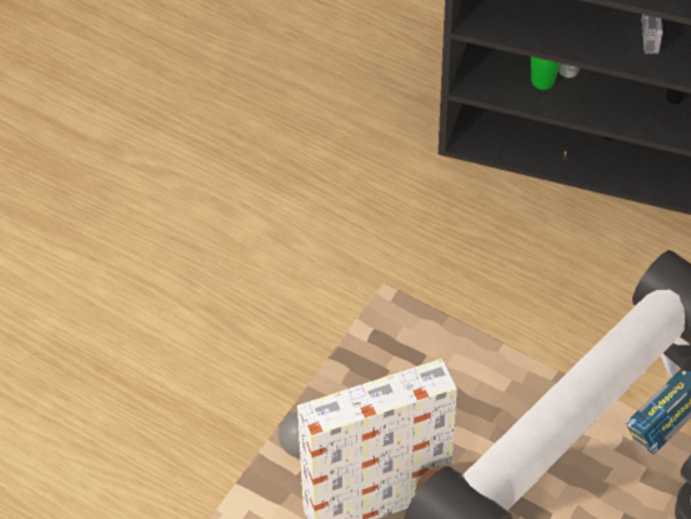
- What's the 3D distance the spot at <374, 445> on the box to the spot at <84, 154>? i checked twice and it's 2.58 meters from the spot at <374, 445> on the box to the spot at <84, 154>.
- 2.58 meters.
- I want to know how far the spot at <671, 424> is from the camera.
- 3.82 meters.
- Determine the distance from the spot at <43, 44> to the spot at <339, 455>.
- 2.97 meters.
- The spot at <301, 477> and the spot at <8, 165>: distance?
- 2.48 meters.
